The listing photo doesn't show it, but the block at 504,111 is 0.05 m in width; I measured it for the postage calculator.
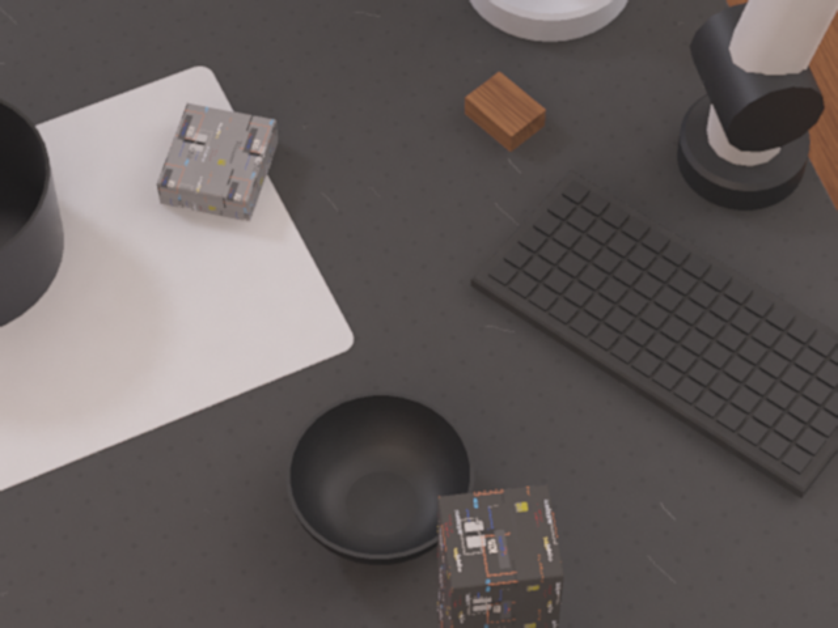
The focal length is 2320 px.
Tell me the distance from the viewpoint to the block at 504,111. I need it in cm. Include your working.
Actual span = 5.0 cm, as given
Edge pixels: (477, 88), (532, 134)
Span in the image = √((532 - 477)² + (134 - 88)²) = 72 px
Depth = focal length · actual span / span in the image = 2320 · 5.0 / 72 = 161.1 cm
